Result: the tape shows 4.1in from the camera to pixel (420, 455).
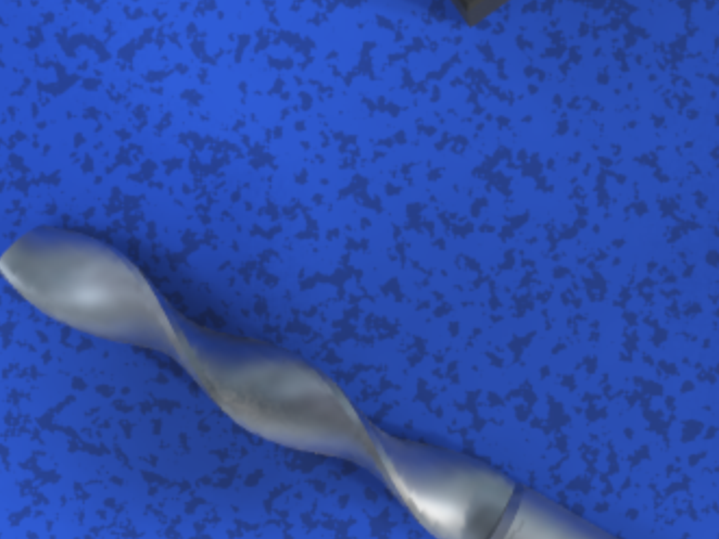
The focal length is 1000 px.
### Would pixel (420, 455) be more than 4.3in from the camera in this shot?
no

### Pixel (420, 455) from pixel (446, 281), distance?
0.7in

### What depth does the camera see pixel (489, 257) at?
4.1in

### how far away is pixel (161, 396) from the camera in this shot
4.4in

